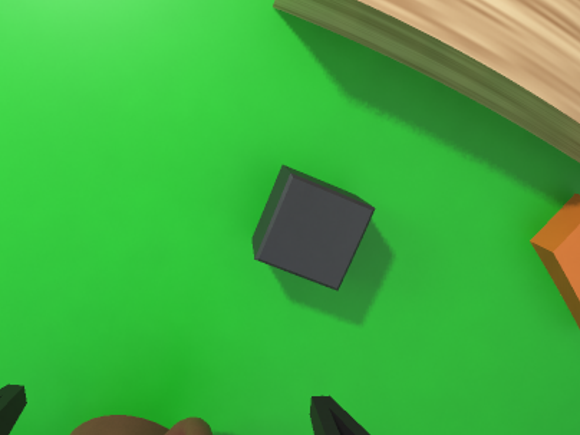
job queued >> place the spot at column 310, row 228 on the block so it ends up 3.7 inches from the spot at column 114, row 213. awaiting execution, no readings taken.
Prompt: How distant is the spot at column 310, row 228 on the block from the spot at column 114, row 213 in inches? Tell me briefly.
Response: That's roughly 3.1 inches.

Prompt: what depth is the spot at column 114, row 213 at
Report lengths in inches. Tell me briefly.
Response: I'd say 7.3 inches.

